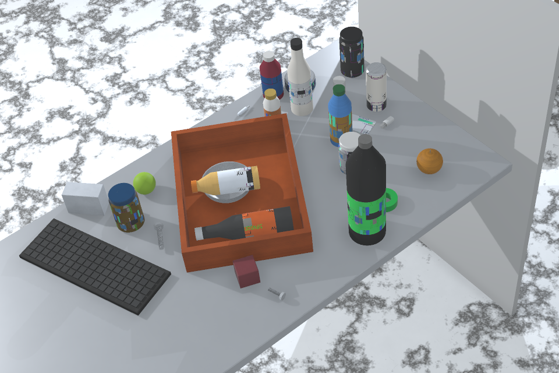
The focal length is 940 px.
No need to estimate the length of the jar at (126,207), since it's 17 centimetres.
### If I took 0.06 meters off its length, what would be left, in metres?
0.11 meters

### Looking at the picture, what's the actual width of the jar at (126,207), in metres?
Roughly 0.09 meters

